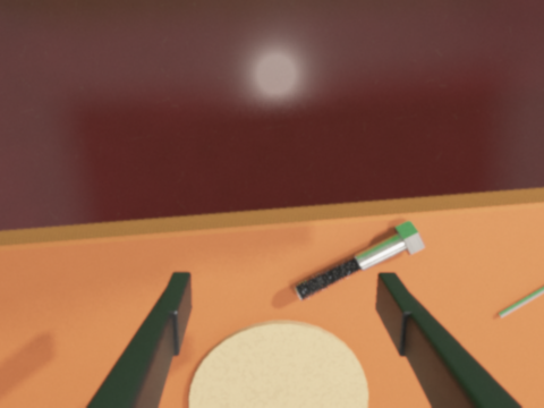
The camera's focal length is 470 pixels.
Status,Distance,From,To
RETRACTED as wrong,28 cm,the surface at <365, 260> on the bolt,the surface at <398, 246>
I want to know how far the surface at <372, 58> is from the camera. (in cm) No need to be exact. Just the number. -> 111
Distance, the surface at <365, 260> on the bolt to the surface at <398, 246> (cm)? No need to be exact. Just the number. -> 2
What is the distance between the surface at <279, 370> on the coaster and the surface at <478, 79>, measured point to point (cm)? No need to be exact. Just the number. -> 108
